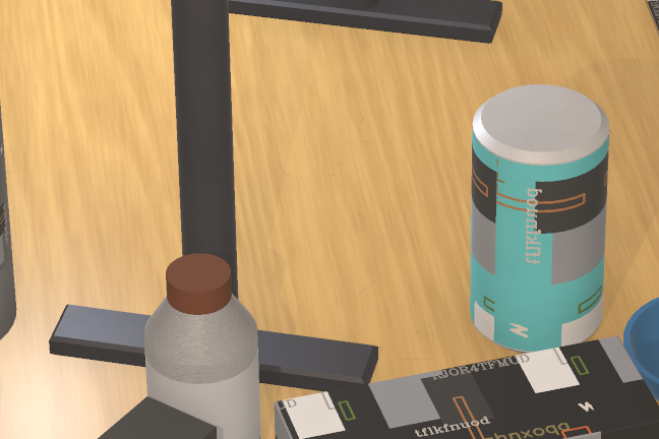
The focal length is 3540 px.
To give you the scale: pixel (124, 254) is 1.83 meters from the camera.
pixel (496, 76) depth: 1.96 meters
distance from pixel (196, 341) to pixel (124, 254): 0.21 meters
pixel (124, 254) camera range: 1.83 meters
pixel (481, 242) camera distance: 1.73 meters
